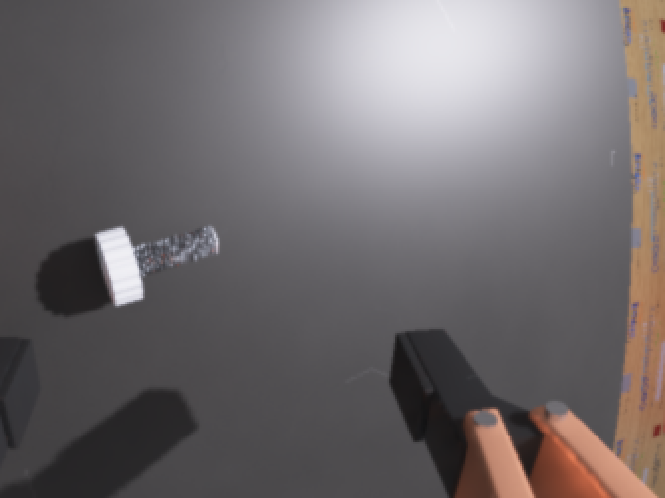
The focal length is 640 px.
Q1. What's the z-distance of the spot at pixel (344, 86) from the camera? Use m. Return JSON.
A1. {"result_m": 0.19}

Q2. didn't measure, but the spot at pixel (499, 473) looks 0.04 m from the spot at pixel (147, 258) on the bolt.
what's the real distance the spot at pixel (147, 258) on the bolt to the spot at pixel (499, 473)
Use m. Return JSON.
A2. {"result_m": 0.1}

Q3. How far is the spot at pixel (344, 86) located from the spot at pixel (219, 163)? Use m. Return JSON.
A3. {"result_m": 0.05}

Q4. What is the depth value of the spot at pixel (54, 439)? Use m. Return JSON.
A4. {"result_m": 0.16}

